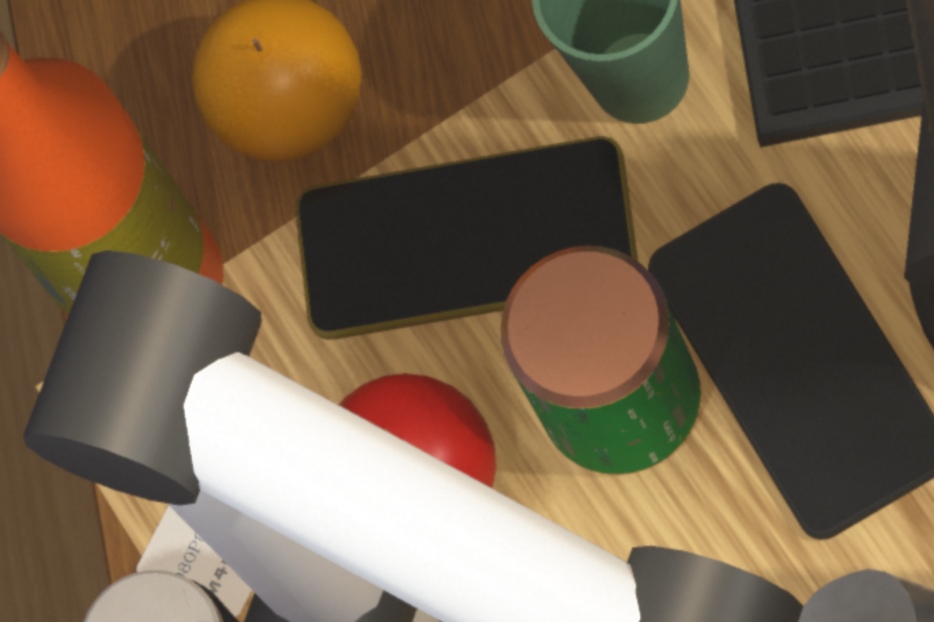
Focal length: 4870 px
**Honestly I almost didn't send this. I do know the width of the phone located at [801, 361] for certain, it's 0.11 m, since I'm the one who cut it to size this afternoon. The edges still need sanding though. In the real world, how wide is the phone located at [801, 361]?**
0.11 m

